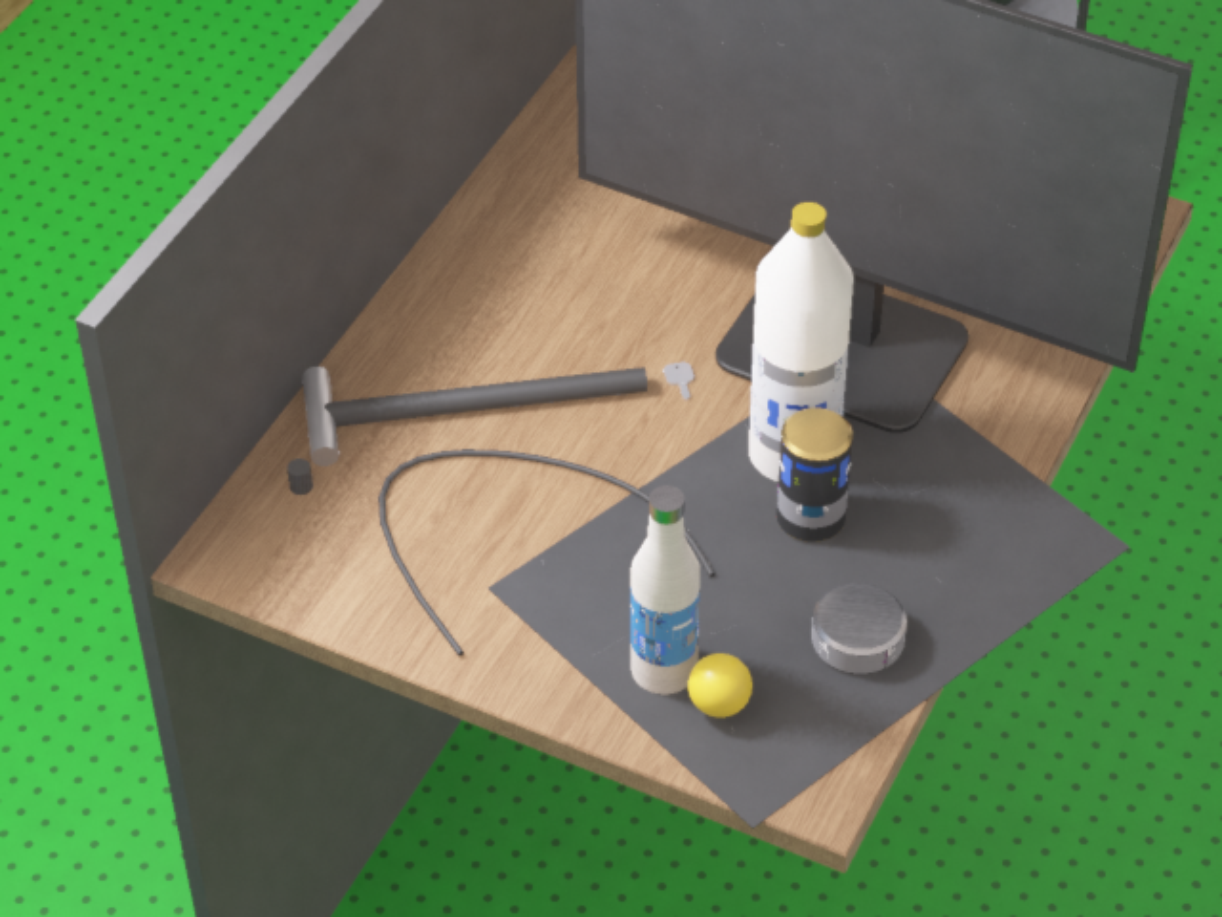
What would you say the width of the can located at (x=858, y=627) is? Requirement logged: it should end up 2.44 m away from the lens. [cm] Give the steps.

Depth ≈ 256.2 cm
Edge pixels: (812, 628), (905, 628)
Size in pixels = 905 - 812 = 93 px
Focal length ≈ 2830 px
True size = depth × size in pixels / focal length = 256.2 × 93 / 2830 = 8.4 cm
